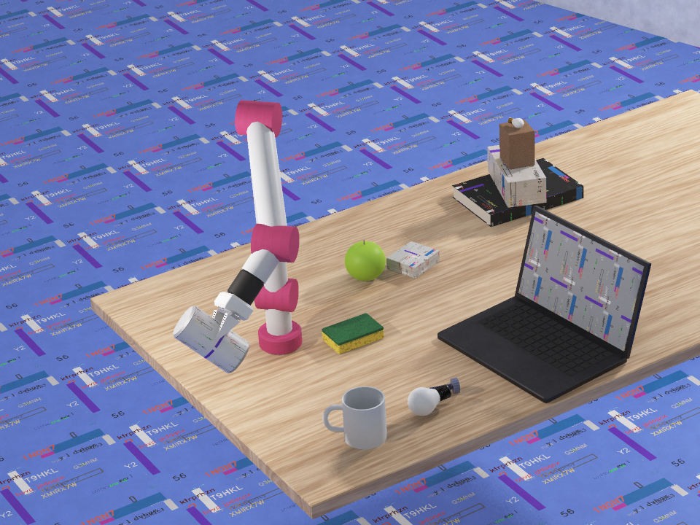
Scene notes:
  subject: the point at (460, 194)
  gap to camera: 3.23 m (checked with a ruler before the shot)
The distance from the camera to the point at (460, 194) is 3.23 m.
